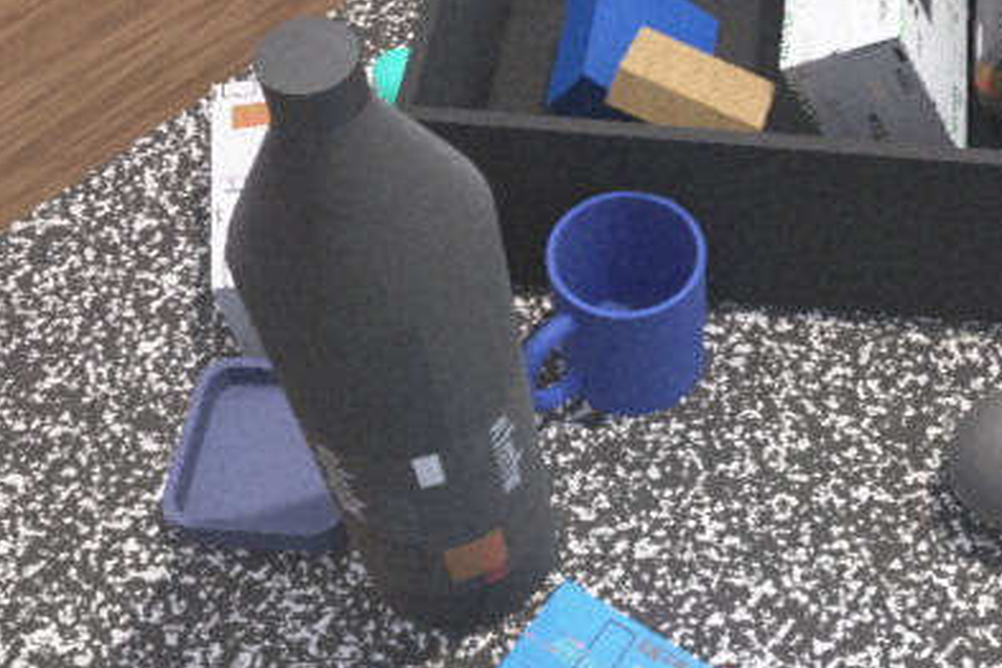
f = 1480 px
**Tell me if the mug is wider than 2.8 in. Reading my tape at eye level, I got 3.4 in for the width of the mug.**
yes

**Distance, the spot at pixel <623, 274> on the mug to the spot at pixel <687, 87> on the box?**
4.8 in

